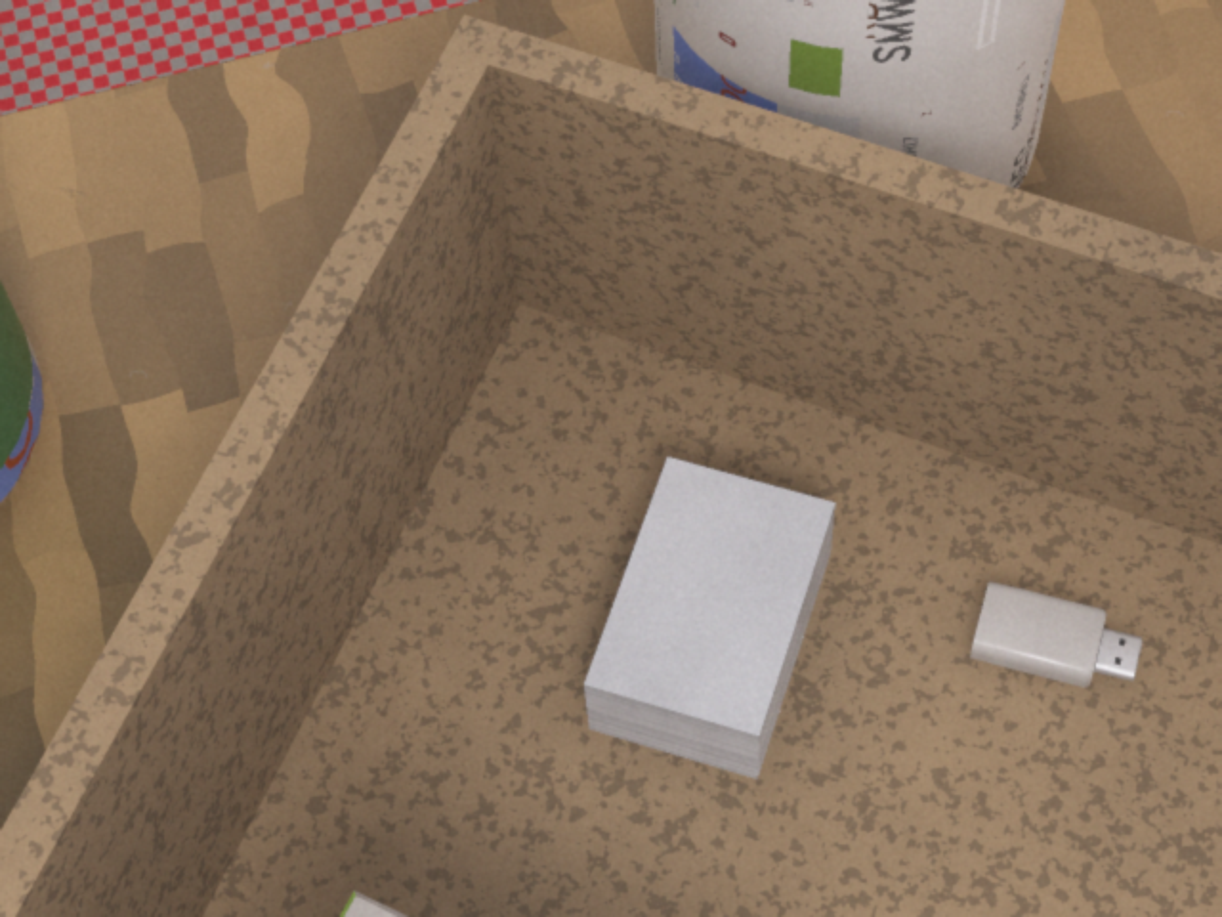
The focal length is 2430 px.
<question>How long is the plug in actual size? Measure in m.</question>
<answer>0.027 m end to end.</answer>
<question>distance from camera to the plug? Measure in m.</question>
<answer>I'd say 0.411 m.</answer>
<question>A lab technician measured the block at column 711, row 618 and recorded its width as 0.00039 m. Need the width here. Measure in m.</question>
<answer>Roughly 0.032 m. The 0.00039 m figure must have the wrong number or unit.</answer>
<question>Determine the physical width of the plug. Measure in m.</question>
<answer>Probably around 0.014 m.</answer>
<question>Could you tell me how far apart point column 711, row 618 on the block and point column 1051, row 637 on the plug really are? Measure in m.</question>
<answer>About 0.059 m apart.</answer>
